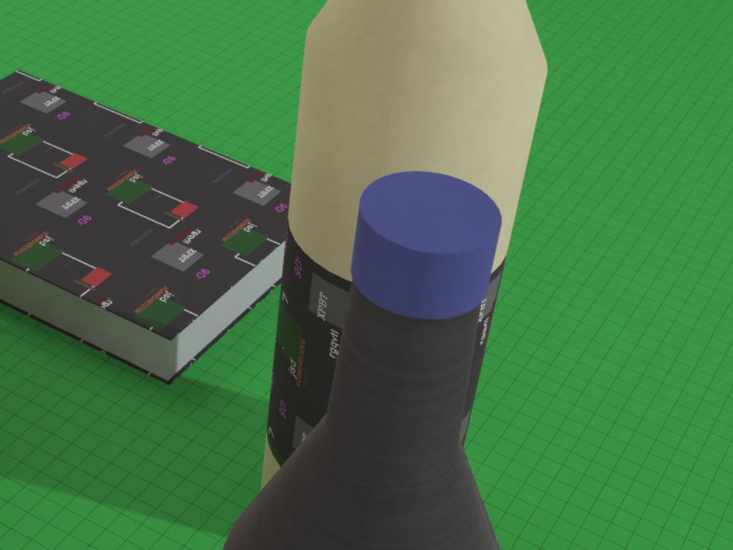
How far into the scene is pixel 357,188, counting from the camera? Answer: Approx. 47.5 cm
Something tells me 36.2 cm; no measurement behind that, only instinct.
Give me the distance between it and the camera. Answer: Approx. 47.5 cm
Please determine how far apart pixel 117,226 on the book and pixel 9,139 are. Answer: Approx. 10.4 cm
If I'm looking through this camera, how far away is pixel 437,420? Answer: Approx. 29.8 cm
